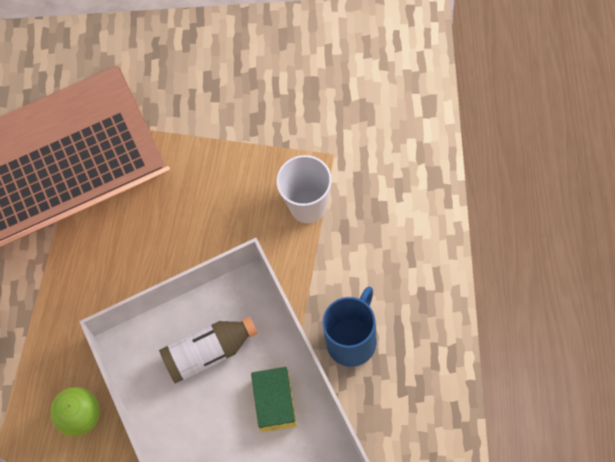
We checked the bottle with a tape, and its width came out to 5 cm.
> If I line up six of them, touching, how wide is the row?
Going by the figure you gave, it's 30 cm.
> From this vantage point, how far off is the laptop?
177 cm from the camera.
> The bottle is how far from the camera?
That's 160 cm.
